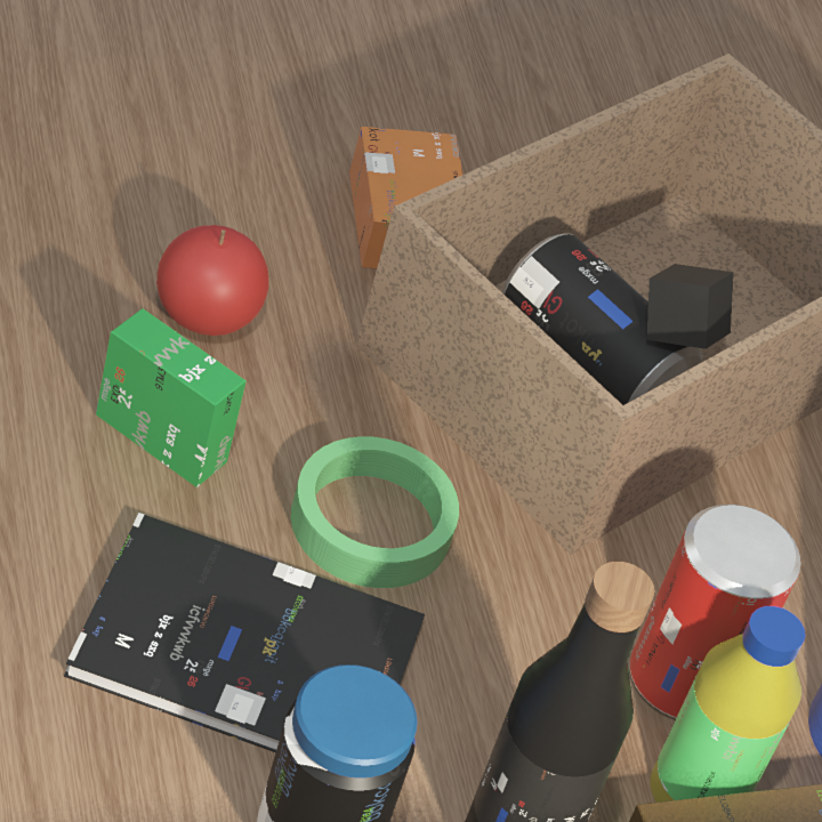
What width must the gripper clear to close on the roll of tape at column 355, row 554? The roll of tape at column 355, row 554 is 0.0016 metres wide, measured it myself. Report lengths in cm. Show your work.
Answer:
0.0016 metres can't be right, so I'll go by the picture.
Distance from the camera ≈ 155.7 cm
Opposite edges: (295, 489), (452, 534)
Span in pixels = √((452 − 295)² + (534 − 489)²) = 163 px
Focal length ≈ 2670 px
True span = distance from the camera × span in pixels / focal length = 155.7 × 163 / 2670 = 9.5 cm
